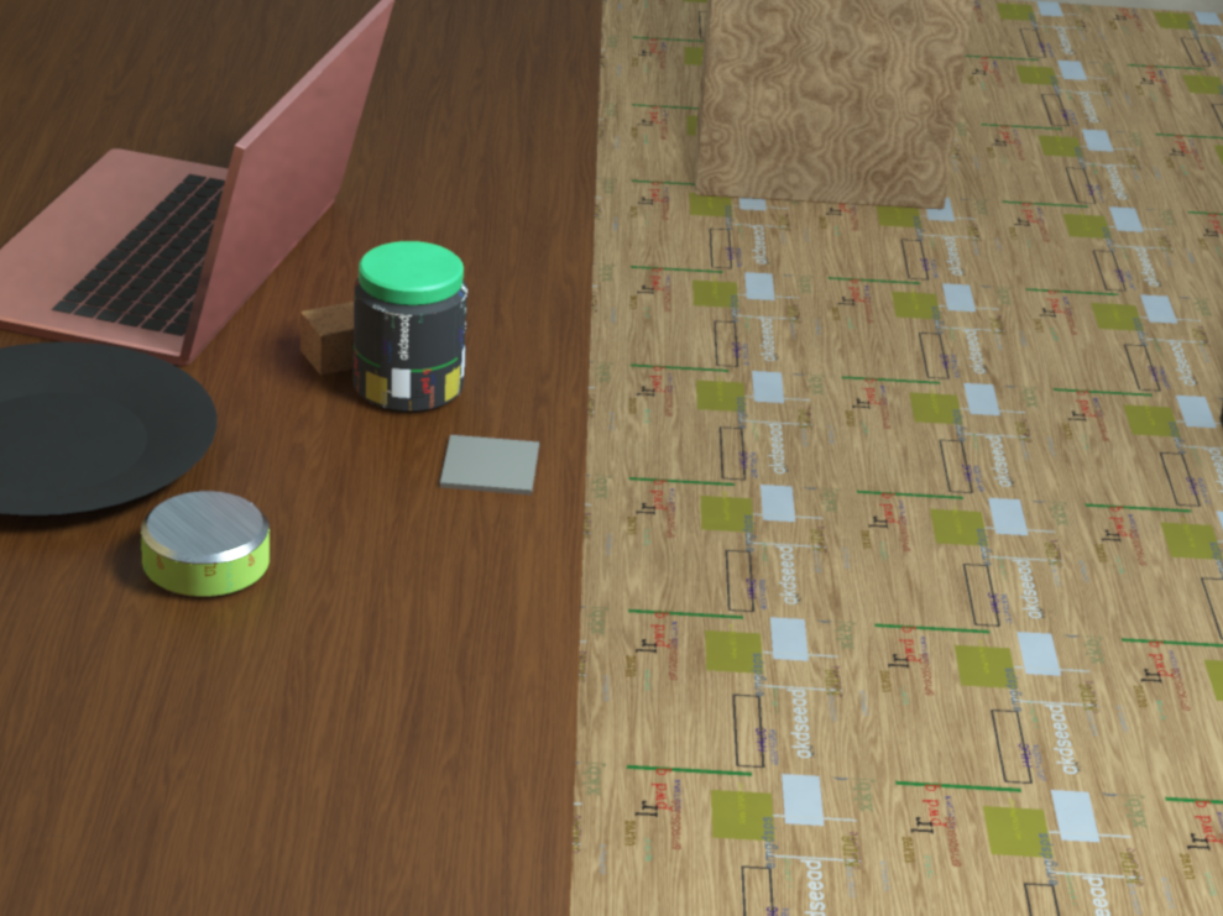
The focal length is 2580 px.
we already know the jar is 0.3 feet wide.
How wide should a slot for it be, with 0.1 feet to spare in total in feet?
0.4 feet
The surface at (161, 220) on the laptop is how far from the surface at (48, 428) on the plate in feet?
1.2 feet
